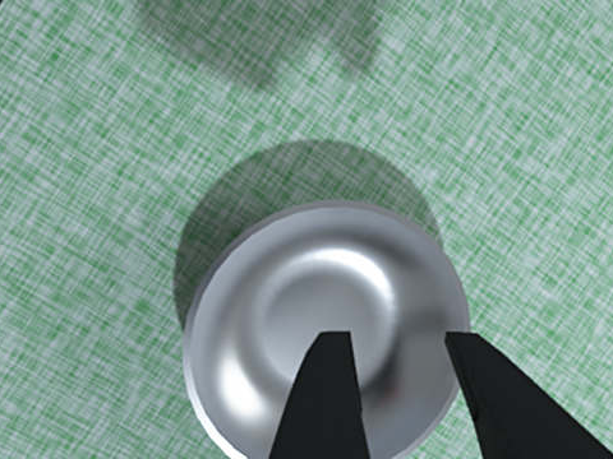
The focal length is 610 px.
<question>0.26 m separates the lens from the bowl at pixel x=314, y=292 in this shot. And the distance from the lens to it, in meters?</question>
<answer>0.26 m.</answer>
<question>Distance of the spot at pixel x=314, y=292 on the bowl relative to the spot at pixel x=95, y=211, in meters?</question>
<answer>0.097 m.</answer>
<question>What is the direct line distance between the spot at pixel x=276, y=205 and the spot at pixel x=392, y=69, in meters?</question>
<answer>0.076 m.</answer>
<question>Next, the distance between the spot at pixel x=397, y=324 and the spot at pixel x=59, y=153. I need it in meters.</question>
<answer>0.159 m.</answer>
